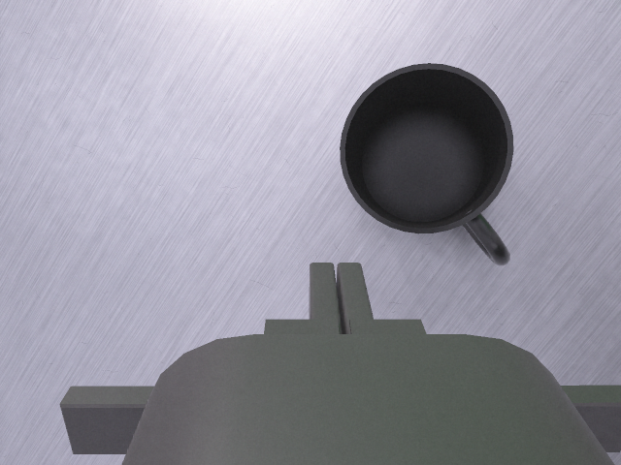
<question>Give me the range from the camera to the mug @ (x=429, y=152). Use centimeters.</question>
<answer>34.1</answer>
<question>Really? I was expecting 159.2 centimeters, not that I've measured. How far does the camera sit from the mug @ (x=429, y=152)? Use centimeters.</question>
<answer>34.1</answer>
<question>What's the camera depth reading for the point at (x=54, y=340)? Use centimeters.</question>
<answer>42.1</answer>
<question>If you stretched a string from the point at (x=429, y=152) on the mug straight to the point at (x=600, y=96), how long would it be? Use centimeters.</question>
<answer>11.5</answer>
